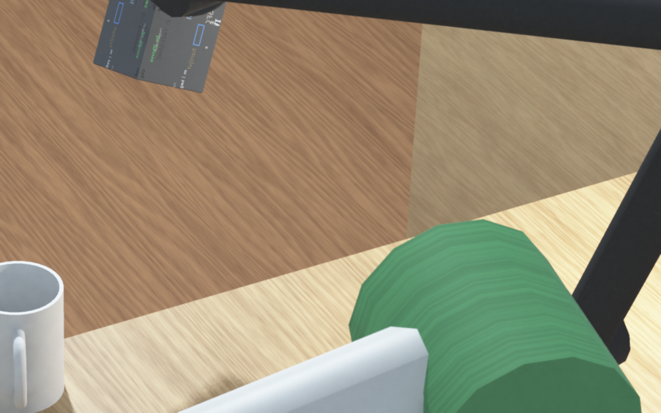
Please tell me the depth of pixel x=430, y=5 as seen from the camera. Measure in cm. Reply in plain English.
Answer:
Looks like 183 centimetres.
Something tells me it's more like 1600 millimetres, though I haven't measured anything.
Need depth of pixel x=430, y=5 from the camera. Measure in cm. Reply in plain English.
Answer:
Around 183 centimetres.
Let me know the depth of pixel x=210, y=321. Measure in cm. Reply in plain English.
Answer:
The camera is 229 centimetres from pixel x=210, y=321.
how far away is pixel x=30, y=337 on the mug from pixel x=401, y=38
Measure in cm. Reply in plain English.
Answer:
Somewhere around 255 centimetres.
